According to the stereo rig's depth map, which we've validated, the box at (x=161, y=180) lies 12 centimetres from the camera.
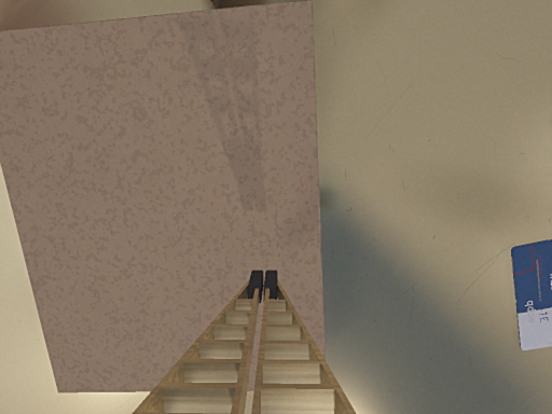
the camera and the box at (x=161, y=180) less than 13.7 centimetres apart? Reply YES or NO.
YES.
